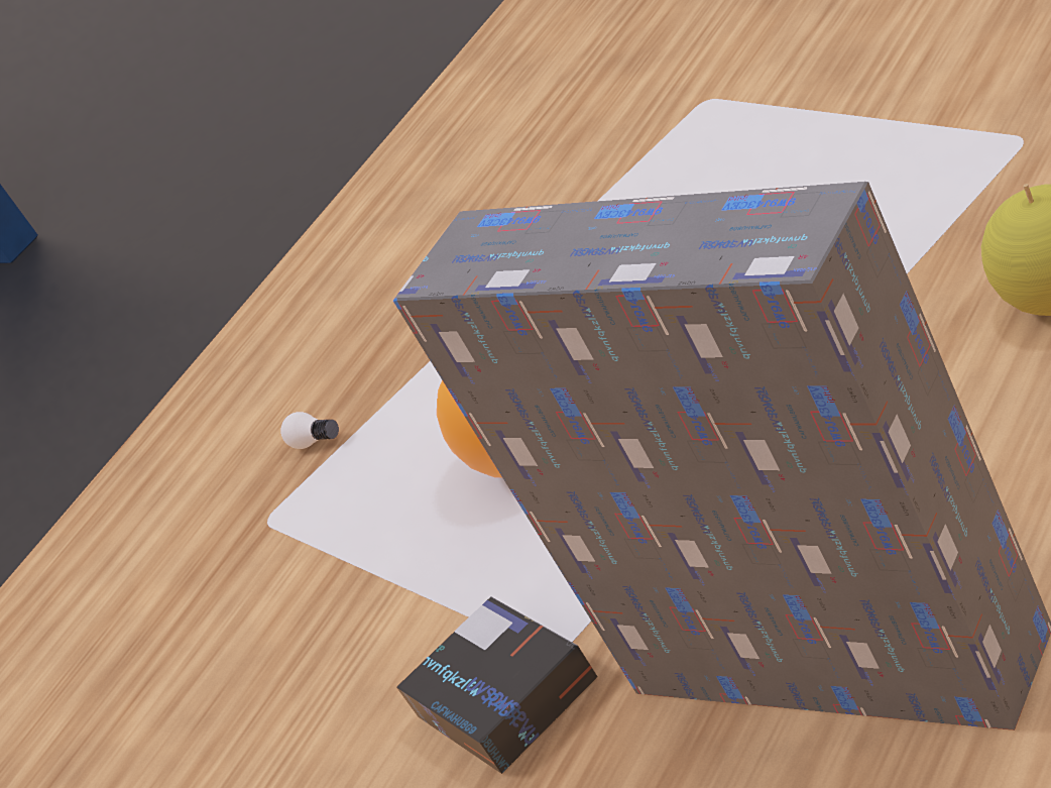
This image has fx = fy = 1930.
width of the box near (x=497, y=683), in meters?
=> It measures about 0.067 m.
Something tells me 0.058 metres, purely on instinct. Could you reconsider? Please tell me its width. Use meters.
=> About 0.067 m.
